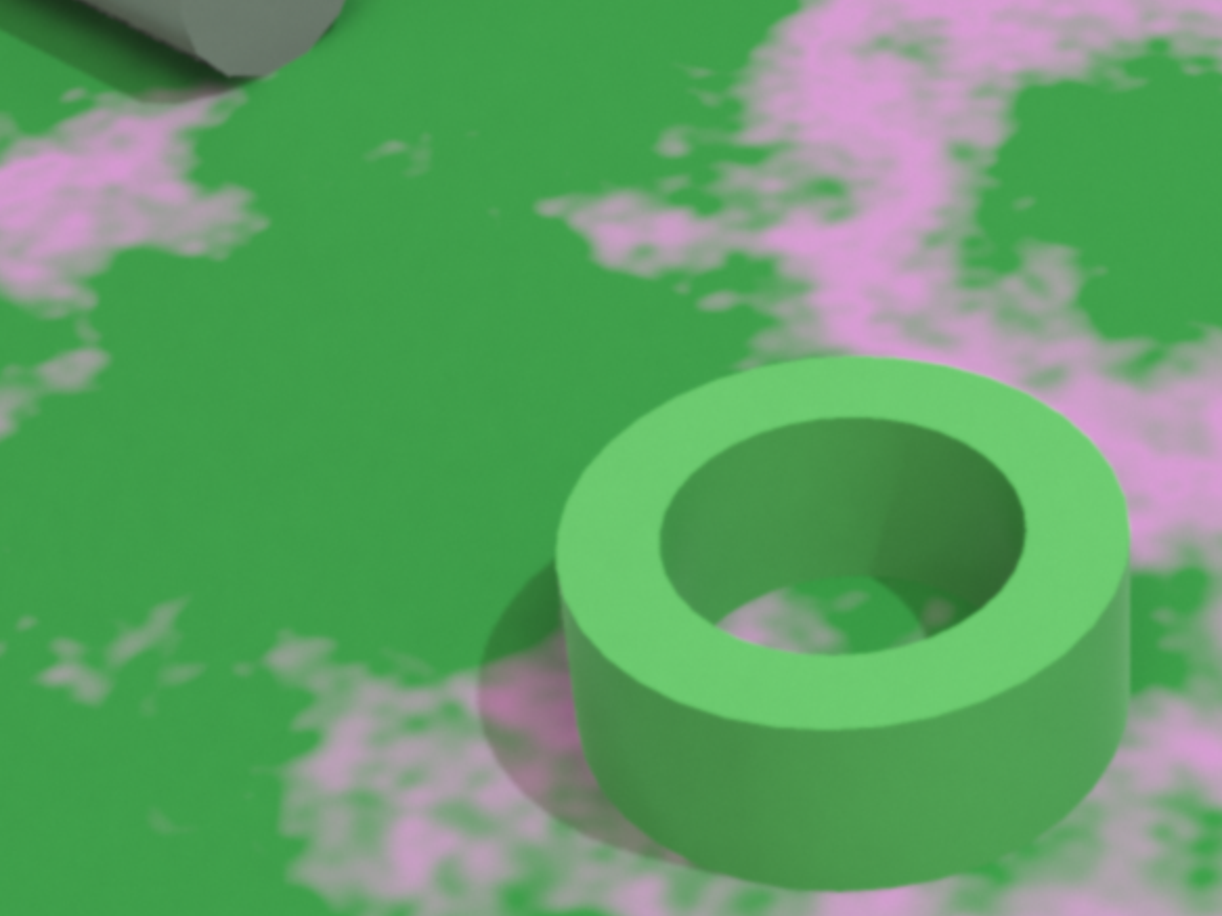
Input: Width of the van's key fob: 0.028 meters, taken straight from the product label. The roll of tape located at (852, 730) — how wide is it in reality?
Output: Somewhere near 0.048 meters.
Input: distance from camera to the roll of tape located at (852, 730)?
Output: The camera is 0.301 meters from the roll of tape located at (852, 730).
